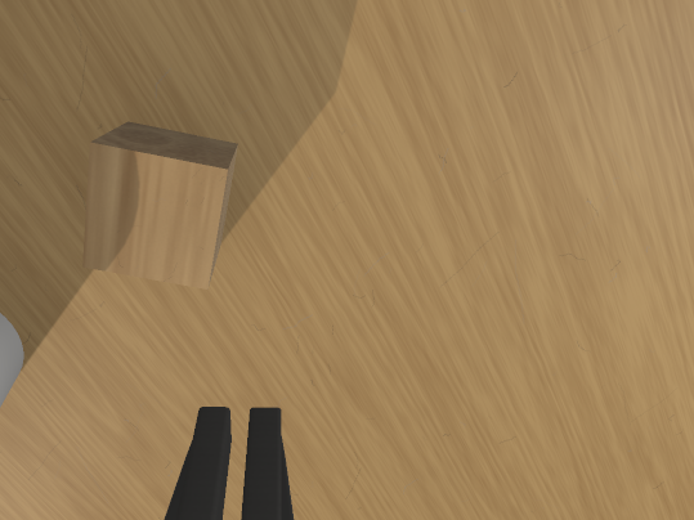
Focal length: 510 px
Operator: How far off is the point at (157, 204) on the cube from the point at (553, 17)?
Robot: My estimate is 0.149 m.
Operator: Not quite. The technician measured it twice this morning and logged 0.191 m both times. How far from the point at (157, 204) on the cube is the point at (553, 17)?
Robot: 0.191 m
